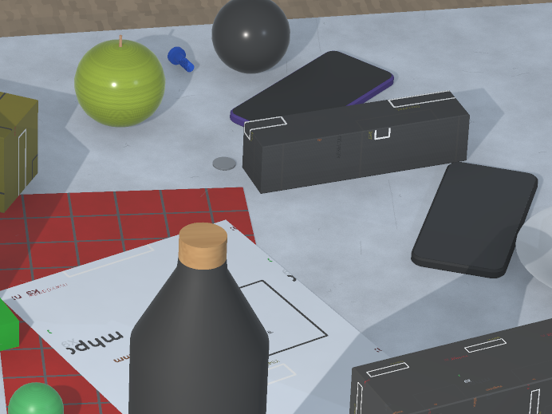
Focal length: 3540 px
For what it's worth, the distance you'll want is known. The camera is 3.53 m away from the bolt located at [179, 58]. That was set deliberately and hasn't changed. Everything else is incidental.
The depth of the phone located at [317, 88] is 3.49 m.
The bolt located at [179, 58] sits 3.53 m from the camera.
